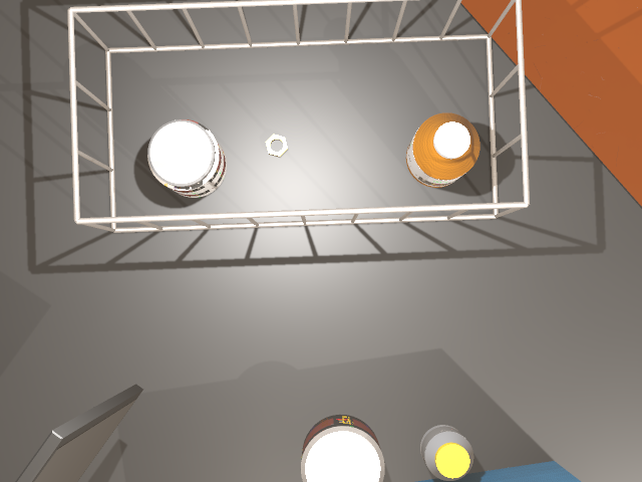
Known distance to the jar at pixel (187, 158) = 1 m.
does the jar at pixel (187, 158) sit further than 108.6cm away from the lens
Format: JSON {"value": false}
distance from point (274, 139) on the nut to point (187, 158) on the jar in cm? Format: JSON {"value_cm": 12.1}
